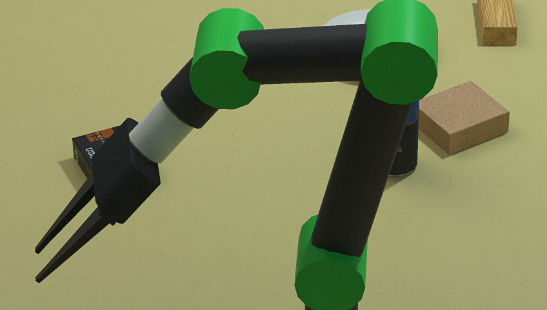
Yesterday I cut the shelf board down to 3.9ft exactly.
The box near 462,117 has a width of 0.3ft.
